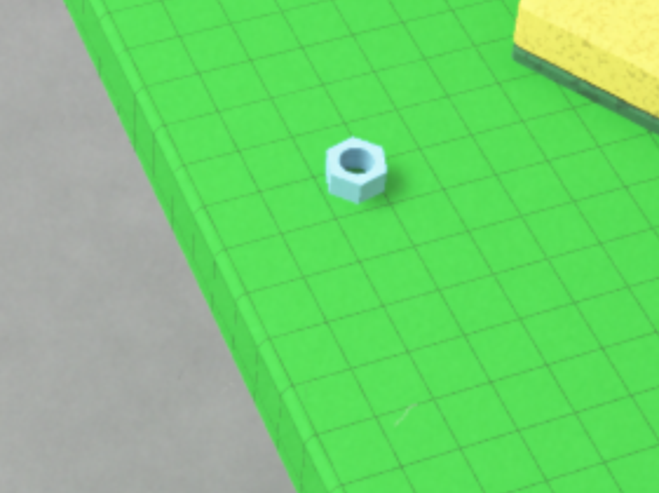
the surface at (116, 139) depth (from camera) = 1652 mm.
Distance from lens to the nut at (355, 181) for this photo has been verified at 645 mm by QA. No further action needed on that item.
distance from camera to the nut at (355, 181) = 645 mm.
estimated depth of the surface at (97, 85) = 1687 mm.
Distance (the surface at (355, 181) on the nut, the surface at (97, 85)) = 1062 mm.
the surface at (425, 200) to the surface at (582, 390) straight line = 77 mm.
